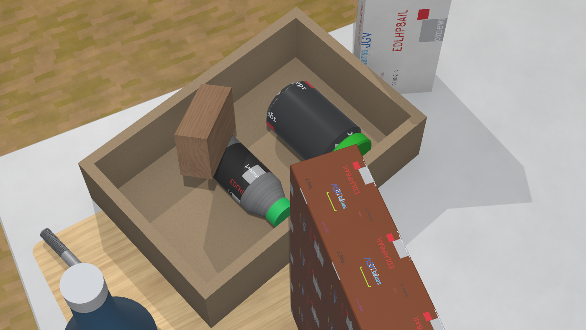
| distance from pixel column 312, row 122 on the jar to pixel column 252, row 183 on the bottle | 9 cm |
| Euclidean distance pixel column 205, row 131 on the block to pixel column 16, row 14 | 129.5 cm |
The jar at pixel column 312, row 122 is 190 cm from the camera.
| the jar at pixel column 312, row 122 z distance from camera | 190 cm |
